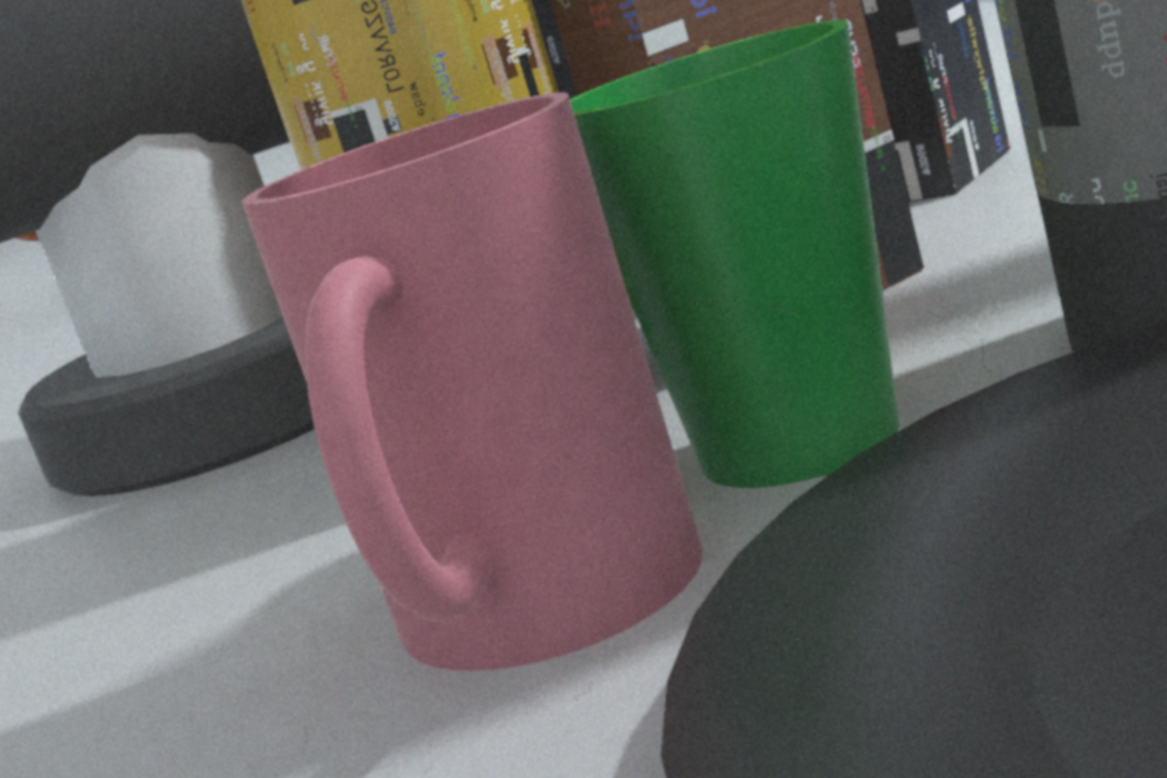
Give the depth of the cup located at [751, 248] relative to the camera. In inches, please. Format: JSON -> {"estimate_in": 12.6}
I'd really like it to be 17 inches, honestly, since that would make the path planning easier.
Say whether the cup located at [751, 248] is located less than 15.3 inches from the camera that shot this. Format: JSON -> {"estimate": true}
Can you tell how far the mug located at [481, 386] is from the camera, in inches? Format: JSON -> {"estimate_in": 11}
